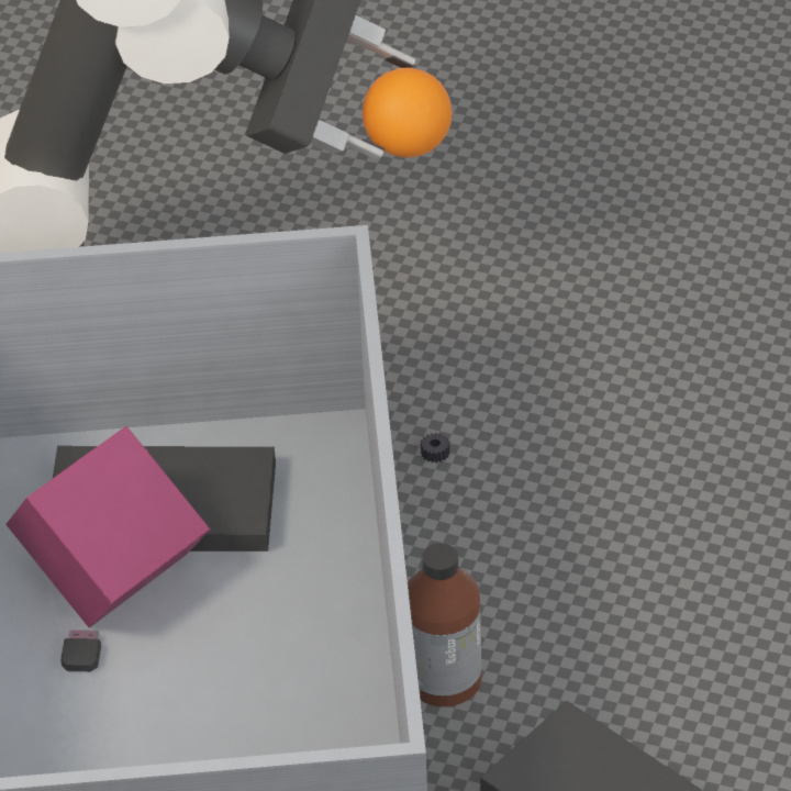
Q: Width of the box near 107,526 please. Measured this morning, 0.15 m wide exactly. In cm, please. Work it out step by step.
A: Real size ~ 15.0 cm (from the question)
So the width is 15.0 cm.
